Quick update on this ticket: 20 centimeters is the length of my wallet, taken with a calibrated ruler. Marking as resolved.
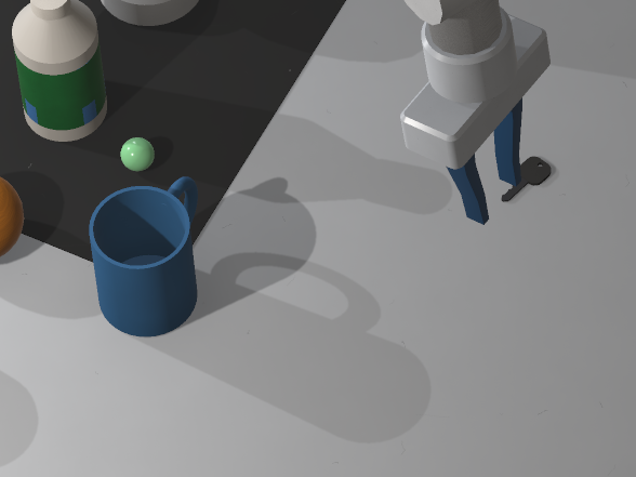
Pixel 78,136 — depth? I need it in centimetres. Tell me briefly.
Looks like 367 cm.
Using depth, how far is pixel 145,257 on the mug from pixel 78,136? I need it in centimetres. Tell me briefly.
The distance is about 13 cm.
